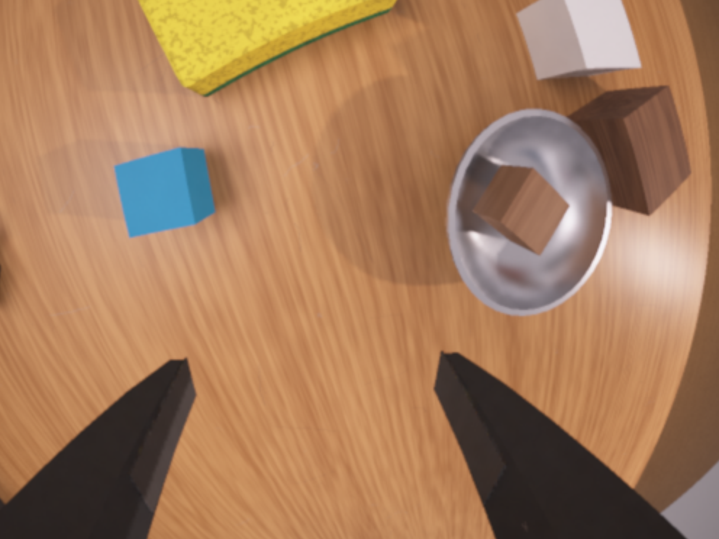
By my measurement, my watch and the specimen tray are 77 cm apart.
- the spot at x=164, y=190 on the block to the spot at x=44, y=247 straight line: 11 cm.
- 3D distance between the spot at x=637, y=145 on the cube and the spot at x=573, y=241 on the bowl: 6 cm.
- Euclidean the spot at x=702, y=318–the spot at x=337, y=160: 239 cm.
